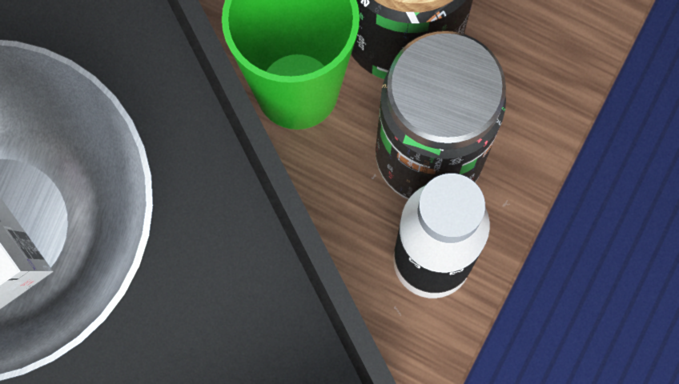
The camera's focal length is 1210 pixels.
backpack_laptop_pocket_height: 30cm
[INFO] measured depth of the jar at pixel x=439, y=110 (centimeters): 57
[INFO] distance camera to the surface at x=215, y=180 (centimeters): 67.5
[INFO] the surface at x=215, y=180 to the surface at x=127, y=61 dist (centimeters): 8.9
